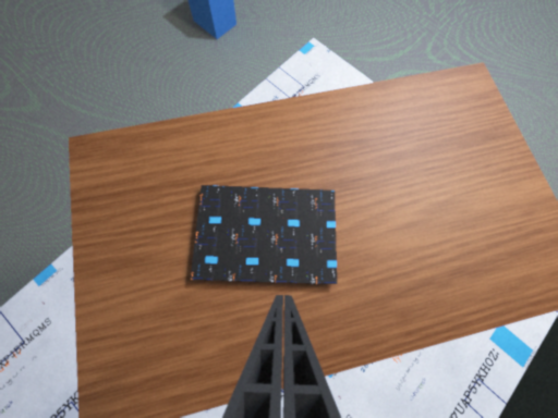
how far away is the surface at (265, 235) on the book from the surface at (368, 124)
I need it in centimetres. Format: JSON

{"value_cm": 23.8}

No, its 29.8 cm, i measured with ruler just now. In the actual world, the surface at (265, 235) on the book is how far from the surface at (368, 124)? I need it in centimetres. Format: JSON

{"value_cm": 29.8}

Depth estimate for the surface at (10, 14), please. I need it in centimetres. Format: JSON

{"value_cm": 177.2}

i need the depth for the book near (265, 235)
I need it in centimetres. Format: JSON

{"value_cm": 44.8}

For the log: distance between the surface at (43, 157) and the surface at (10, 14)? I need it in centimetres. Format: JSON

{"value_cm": 110.3}

